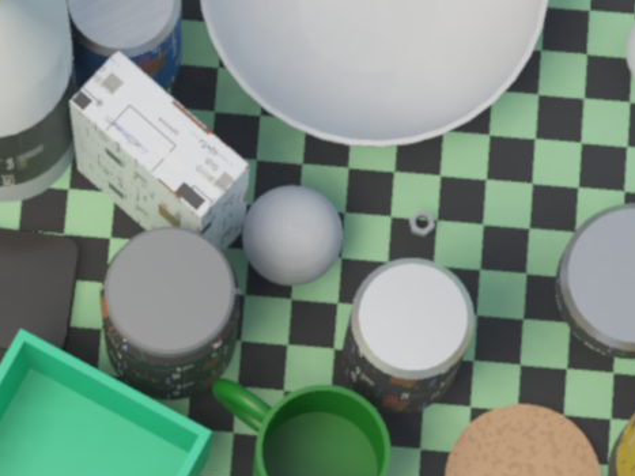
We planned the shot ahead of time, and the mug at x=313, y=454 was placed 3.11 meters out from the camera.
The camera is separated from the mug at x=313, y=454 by 3.11 meters.
